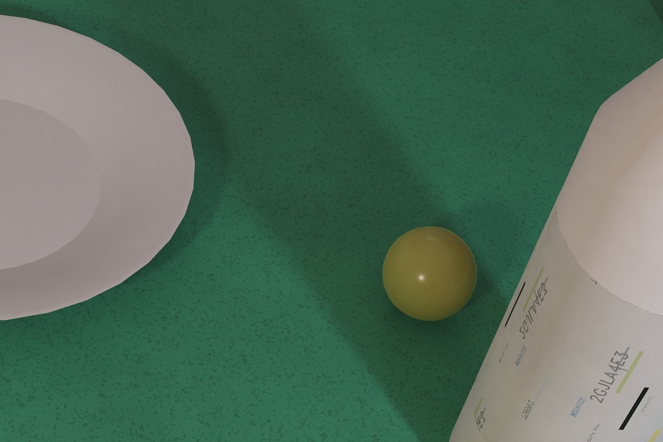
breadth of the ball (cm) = 4.2
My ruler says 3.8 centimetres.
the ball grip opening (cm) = 3.8
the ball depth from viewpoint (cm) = 52.5
